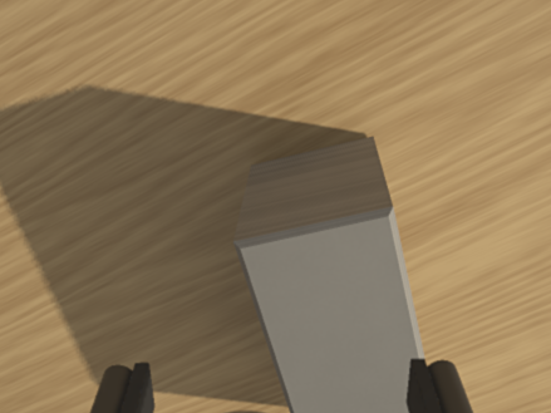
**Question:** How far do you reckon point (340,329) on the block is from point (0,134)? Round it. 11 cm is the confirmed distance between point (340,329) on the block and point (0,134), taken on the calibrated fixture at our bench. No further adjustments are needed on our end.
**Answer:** I get 11 cm.

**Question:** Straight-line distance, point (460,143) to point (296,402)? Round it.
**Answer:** Straight line: 8 cm.

